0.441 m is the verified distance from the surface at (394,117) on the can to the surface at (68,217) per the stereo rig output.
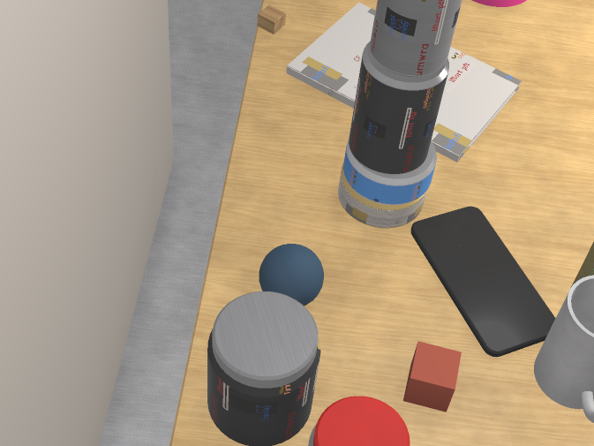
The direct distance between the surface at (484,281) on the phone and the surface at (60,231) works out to 0.468 m.
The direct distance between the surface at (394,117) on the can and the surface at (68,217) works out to 0.441 m.
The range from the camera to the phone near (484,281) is 0.867 m.
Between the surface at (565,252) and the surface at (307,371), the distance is 0.336 m.
